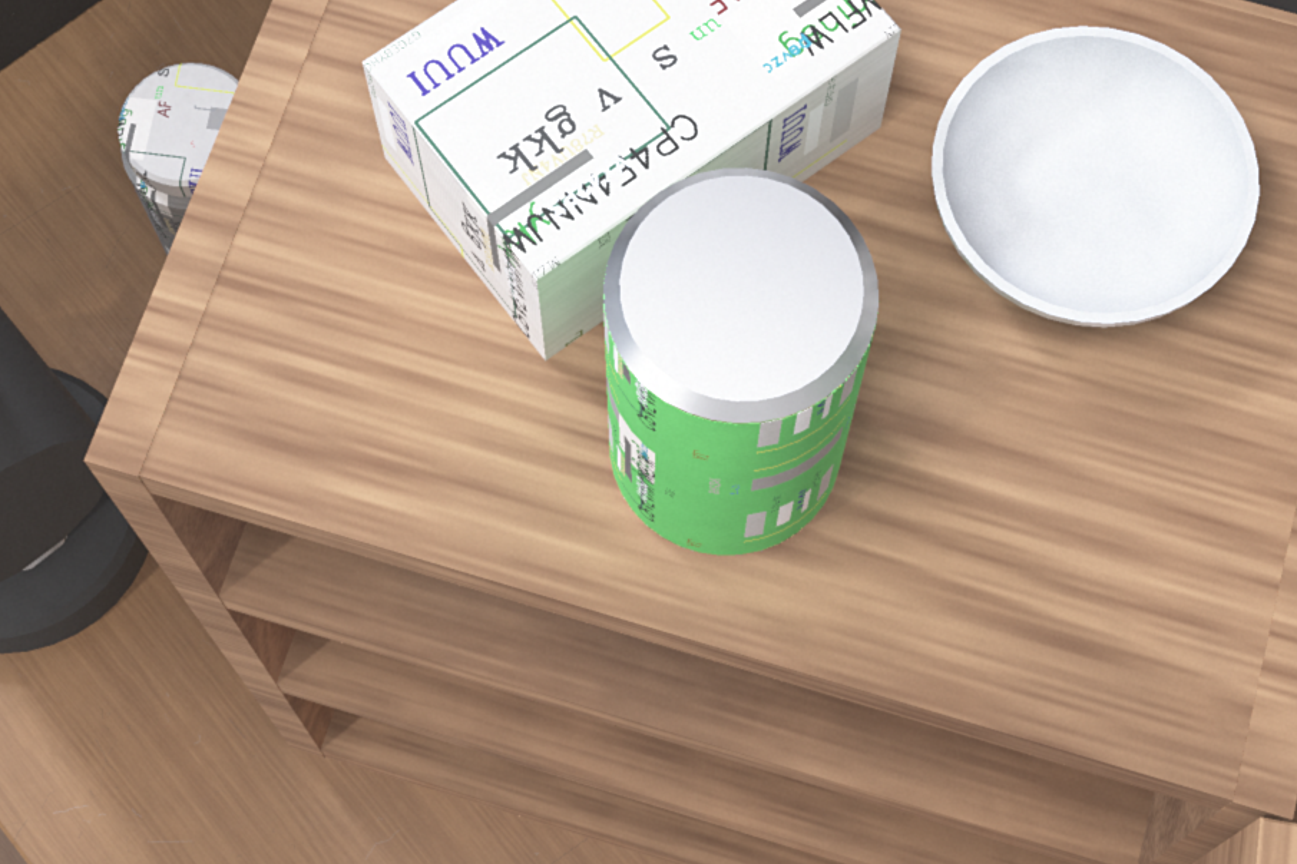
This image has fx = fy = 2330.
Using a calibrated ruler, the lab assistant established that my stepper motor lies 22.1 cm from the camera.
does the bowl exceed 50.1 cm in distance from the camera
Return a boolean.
True
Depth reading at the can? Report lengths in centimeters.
54.7
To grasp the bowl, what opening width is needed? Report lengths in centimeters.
9.3
